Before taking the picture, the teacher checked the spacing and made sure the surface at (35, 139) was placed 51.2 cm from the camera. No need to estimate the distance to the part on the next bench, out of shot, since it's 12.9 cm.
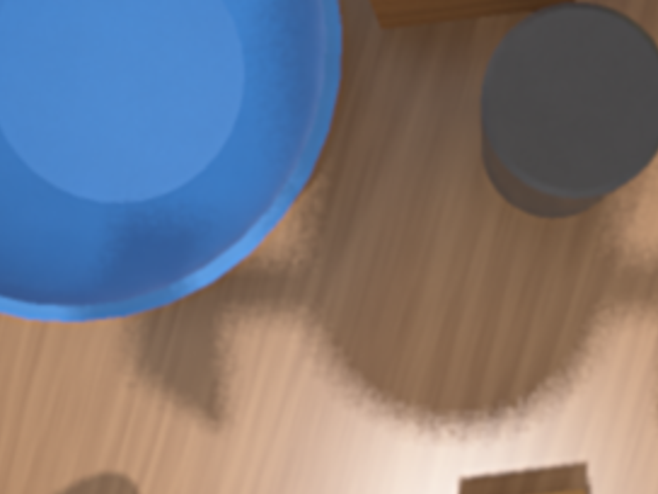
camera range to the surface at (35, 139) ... 51.2 cm
